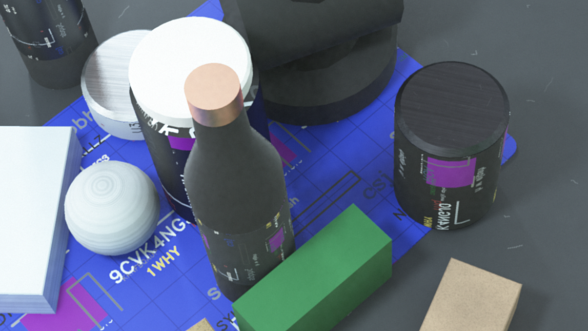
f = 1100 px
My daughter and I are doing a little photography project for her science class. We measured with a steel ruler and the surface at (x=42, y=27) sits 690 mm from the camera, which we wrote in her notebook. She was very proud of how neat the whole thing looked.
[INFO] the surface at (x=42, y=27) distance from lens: 690 mm
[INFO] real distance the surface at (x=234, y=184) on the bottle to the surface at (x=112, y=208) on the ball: 123 mm
